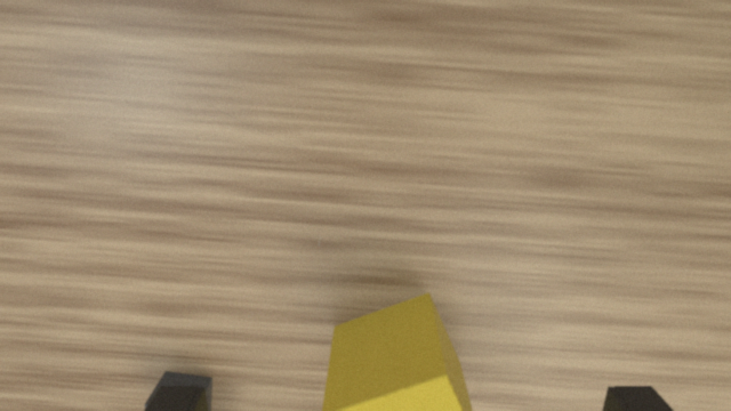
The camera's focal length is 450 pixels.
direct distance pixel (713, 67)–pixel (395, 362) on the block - 176 mm
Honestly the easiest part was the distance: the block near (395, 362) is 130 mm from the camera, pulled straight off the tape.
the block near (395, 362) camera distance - 130 mm
